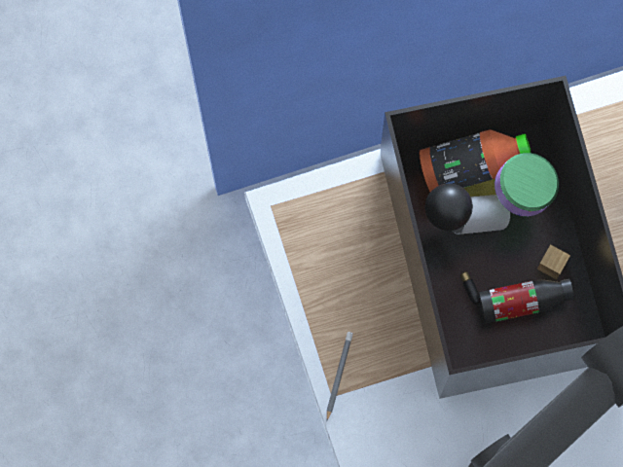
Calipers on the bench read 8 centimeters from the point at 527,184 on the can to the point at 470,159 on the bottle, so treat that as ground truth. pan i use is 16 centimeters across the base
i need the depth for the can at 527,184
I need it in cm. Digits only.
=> 189
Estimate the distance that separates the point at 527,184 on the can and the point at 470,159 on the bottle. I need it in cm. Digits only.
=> 8
